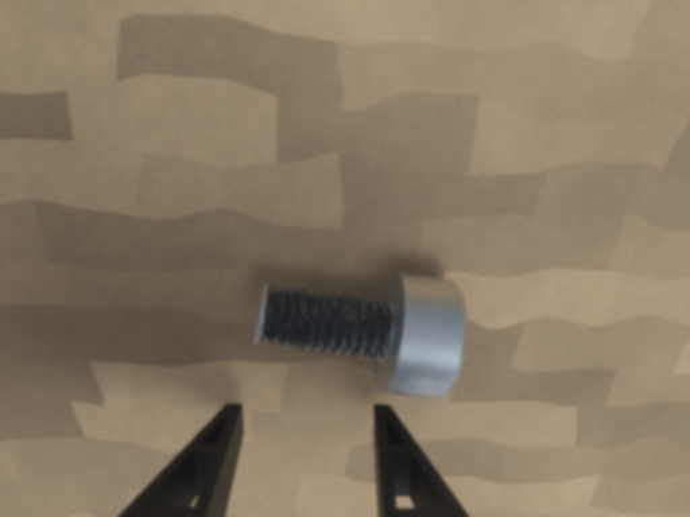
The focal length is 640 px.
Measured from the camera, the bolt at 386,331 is 156mm away.
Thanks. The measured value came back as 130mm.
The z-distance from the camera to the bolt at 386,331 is 130mm.
